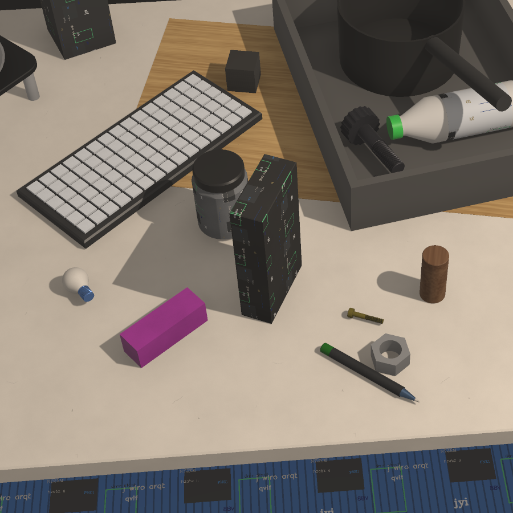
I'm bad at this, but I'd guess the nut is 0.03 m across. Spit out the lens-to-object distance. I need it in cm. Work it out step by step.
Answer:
Actual size ≈ 4.3 cm
Endpoints: (370, 353), (409, 356)
Size in the image = √((409 - 370)² + (356 - 353)²) = 39 px
Focal length ≈ 1150 px
Depth = focal length × actual size / size in the image = 1150 × 4.3 / 39 = 126.8 cm
